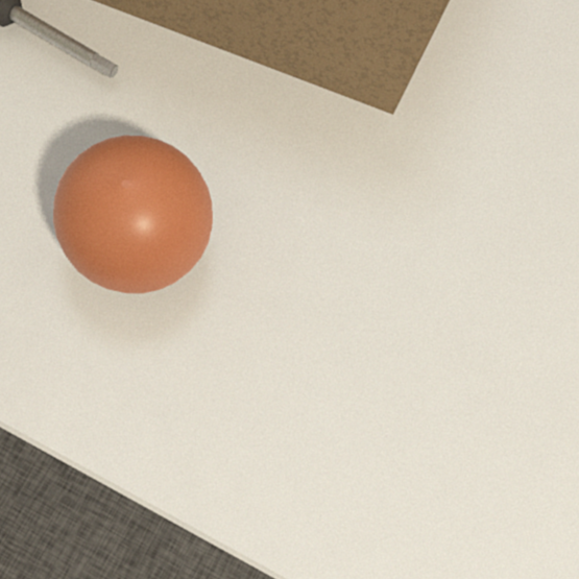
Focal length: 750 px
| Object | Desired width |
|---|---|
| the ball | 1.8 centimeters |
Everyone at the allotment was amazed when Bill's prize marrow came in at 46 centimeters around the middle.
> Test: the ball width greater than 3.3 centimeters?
yes
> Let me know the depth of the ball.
around 24.2 centimeters
